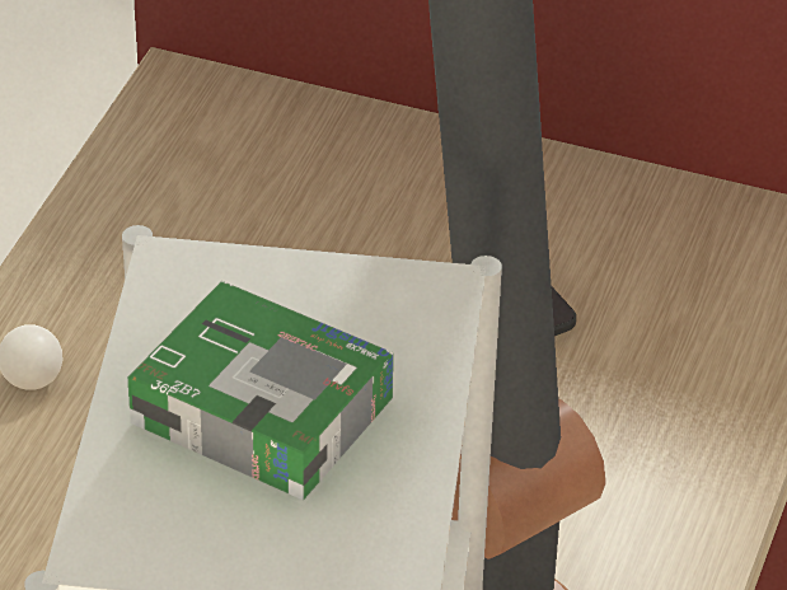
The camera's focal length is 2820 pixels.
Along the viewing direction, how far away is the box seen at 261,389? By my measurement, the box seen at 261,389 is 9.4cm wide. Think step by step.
Actual size = 9.4 cm, as given
Endpoints: (162, 343), (361, 432)
Apparent size = √((361 - 162)² + (432 - 343)²) = 218 px
Depth = focal length × actual size / apparent size = 2820 × 9.4 / 218 = 121.6 cm
